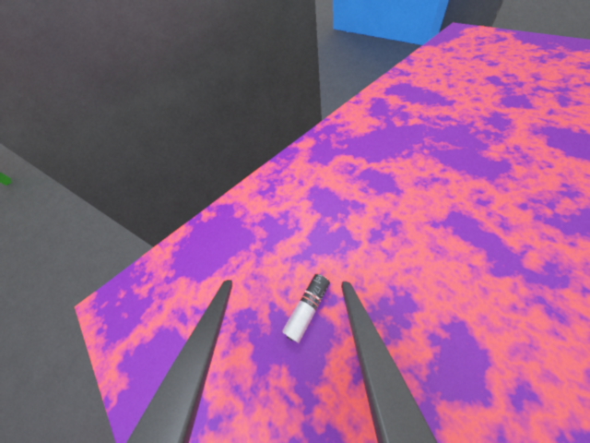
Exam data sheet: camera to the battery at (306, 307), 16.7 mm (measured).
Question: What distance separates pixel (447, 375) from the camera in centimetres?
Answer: 14.5 centimetres

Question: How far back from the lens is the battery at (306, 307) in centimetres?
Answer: About 16.7 centimetres, going by the photo. Is 16.7 mm a typo?

